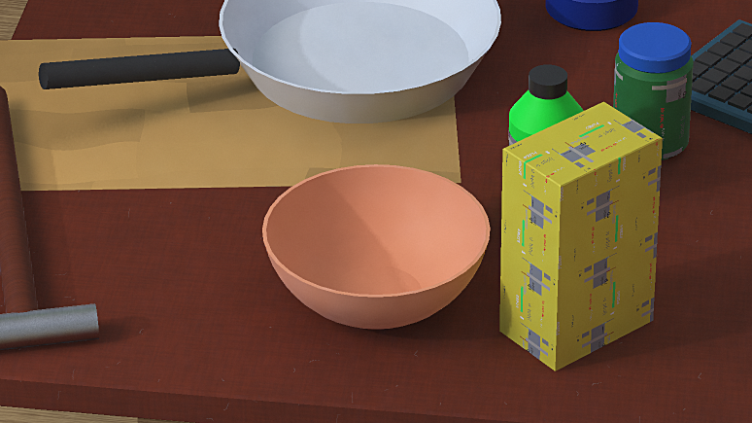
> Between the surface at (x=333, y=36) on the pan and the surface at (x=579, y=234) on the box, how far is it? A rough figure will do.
~0.5 m
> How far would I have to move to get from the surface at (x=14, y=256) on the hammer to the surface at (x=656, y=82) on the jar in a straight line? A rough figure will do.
Looks like 0.5 m.
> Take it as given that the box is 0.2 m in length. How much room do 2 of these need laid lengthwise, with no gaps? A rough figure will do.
Going by the figure you gave, it's 0.4 m.
